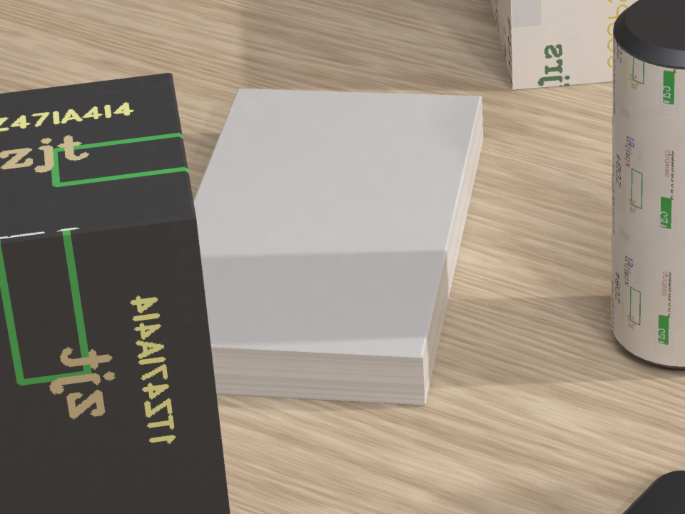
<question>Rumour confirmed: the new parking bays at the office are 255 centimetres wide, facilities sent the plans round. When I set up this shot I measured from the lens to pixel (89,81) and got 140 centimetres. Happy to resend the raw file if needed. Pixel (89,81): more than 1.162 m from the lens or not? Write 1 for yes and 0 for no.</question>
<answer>1</answer>
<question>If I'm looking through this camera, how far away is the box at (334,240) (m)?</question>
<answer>approximately 1.185 m</answer>
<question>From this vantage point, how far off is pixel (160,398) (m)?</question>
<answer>approximately 0.751 m</answer>
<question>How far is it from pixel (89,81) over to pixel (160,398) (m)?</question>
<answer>approximately 0.673 m</answer>
